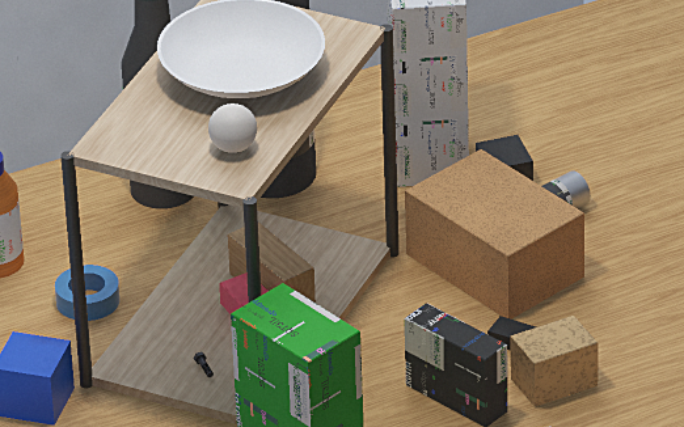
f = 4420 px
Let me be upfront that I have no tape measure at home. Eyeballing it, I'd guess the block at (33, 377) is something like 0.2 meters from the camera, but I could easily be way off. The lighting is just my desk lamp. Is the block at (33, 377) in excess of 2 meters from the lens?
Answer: yes
